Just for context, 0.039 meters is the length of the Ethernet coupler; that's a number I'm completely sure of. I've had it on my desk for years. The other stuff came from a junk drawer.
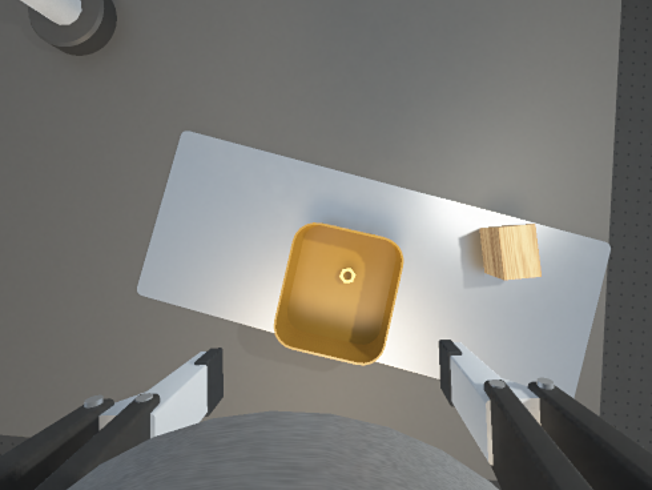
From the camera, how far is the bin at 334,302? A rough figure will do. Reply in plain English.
Depth: 0.38 meters.

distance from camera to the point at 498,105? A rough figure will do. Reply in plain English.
I'd say 0.35 meters.

